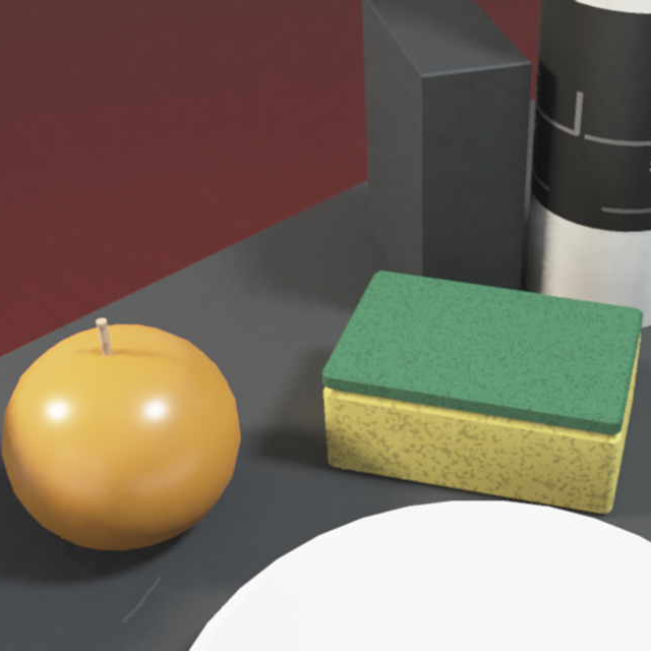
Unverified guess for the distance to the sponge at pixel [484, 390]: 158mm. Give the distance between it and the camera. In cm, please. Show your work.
Real size ≈ 8.6 cm
Edges: (328, 360), (629, 412)
Apparent size = √((629 − 328)² + (412 − 360)²) = 305 px
Focal length ≈ 1200 px
Distance from the camera = focal length × real size / apparent size = 1200 × 8.6 / 305 = 33.8 cm
